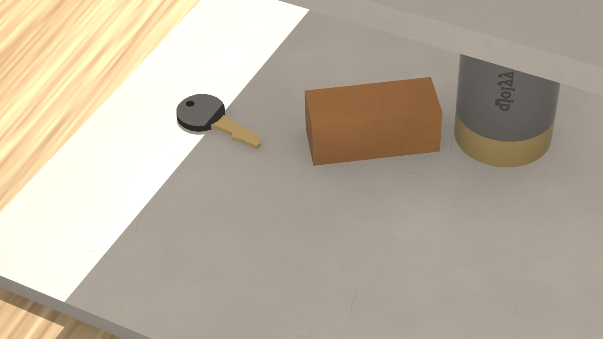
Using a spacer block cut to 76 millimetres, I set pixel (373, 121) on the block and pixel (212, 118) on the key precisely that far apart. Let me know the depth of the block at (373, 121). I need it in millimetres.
521 millimetres
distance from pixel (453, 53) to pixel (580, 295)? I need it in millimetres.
153 millimetres
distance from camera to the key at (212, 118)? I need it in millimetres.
553 millimetres
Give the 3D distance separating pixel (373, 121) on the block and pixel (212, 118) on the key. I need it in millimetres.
76 millimetres
